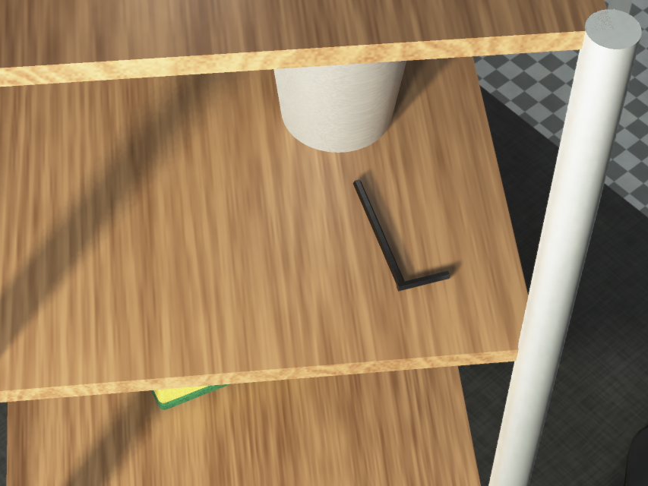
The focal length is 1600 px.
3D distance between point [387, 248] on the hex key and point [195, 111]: 4.7 in
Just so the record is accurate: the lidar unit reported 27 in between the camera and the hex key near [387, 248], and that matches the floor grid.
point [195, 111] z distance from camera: 29 in
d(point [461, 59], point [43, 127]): 7.8 in
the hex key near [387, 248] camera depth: 27 in
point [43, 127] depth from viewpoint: 28.7 in
